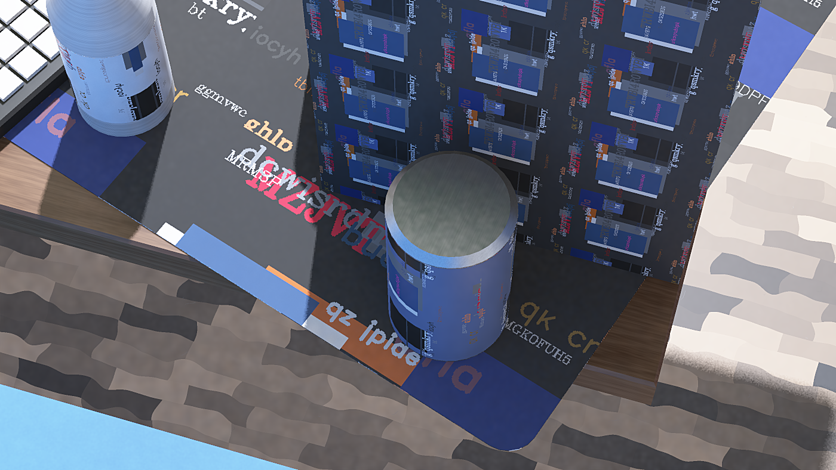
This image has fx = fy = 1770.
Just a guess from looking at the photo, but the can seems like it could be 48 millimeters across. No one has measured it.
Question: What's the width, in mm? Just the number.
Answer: 64

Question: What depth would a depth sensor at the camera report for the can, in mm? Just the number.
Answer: 860

